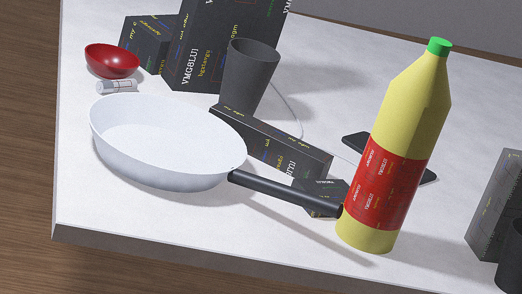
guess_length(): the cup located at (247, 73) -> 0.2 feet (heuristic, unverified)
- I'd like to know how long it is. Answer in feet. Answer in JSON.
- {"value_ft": 0.4}
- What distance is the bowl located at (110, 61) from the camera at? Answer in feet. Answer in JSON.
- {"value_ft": 6.2}
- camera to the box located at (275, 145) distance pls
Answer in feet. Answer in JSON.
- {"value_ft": 5.6}
